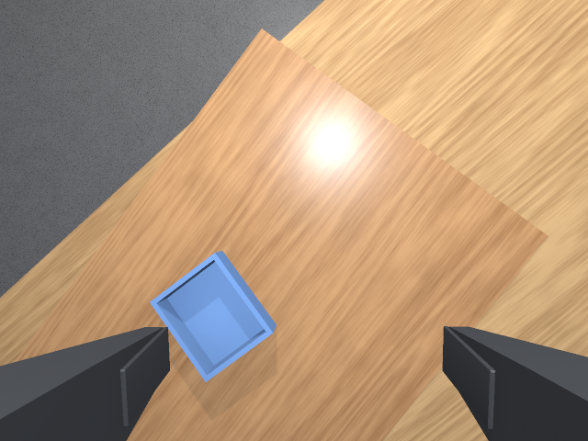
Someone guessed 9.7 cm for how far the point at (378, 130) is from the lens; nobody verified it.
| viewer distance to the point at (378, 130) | 34.9 cm |
